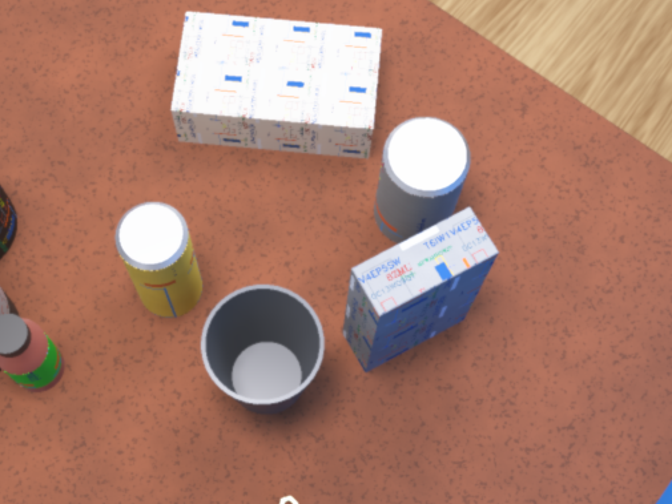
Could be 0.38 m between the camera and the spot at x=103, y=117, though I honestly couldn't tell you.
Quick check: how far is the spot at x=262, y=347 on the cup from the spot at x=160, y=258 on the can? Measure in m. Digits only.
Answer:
0.15
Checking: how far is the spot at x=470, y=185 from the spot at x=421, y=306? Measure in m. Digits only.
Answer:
0.21
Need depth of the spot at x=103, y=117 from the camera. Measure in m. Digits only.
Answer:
0.98
